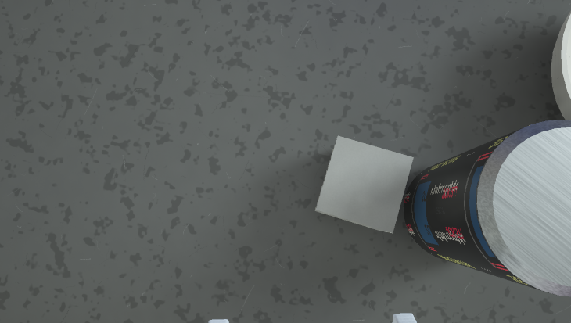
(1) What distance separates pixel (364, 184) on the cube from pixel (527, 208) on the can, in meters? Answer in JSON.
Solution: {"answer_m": 0.091}
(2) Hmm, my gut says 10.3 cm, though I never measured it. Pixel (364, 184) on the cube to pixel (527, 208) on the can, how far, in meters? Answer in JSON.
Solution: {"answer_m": 0.091}
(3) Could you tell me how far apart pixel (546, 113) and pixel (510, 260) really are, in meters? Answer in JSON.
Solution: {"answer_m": 0.175}
